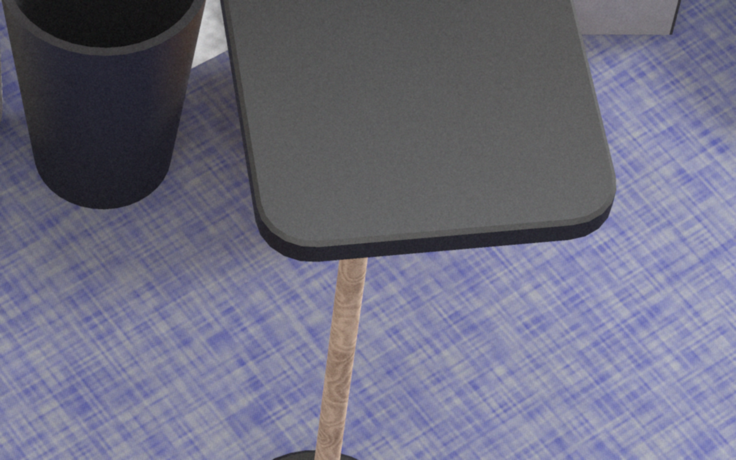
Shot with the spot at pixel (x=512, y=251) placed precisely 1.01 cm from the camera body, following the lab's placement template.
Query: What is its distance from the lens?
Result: Roughly 1.01m. The 1.01 cm figure must have the wrong number or unit.
